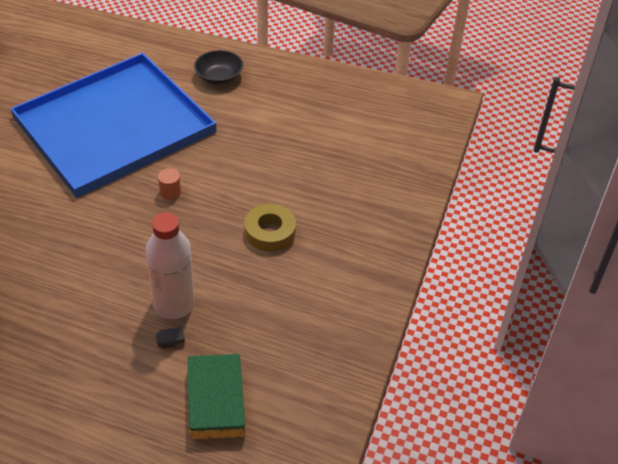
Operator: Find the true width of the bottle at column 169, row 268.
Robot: I'd estimate 0.05 meters.
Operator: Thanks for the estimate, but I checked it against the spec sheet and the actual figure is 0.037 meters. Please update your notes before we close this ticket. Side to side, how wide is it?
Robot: 0.037 meters wide.
